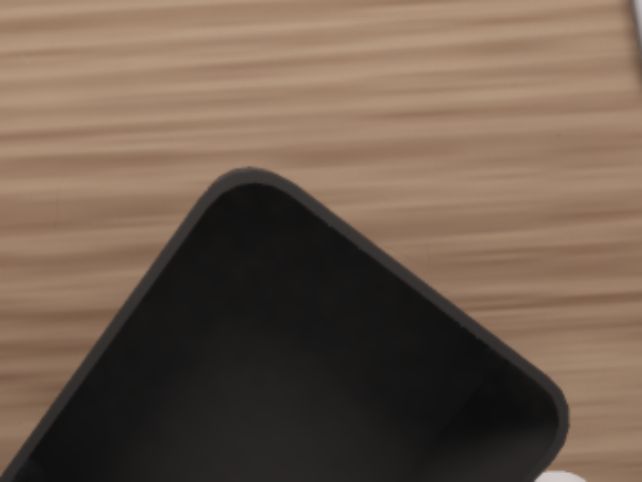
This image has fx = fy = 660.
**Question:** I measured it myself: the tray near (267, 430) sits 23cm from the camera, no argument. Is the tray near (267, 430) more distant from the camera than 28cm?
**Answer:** Nope.

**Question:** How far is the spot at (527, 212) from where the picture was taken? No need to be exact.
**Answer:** 24cm.

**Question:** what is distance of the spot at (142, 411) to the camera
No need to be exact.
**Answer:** 22cm.

